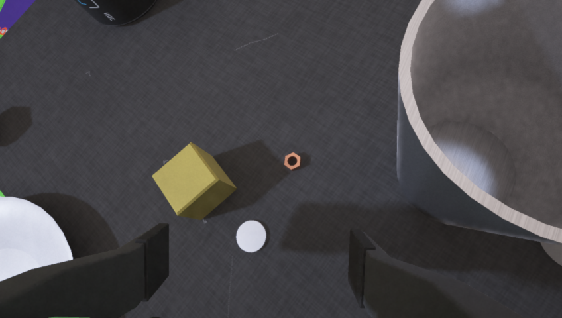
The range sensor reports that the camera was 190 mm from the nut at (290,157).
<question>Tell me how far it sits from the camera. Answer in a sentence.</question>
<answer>The nut at (290,157) sits 190 mm from the camera.</answer>
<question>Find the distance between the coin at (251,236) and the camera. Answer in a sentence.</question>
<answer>The range from the camera to the coin at (251,236) is 183 mm.</answer>
